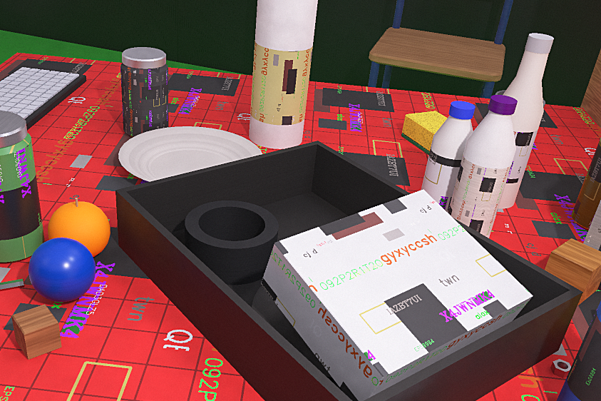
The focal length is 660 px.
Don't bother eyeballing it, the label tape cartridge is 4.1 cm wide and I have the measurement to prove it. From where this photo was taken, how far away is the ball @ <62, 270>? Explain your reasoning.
Real size: about 6.4 cm
Edge pixels: (28, 269), (95, 269)
Apparent size = 95 - 28 = 67 px
Distance = focal length * real size / apparent size = 660 * 6.4 / 67 = 63.0 cm
